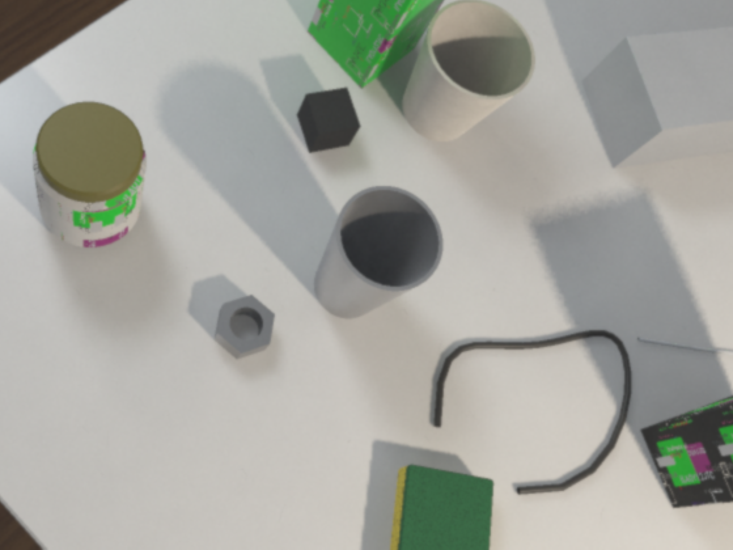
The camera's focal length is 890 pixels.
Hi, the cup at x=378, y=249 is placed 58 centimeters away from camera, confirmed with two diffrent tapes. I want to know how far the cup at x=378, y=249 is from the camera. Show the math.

Distance = 58.0 cm, as given
So the depth is 58.0 cm.
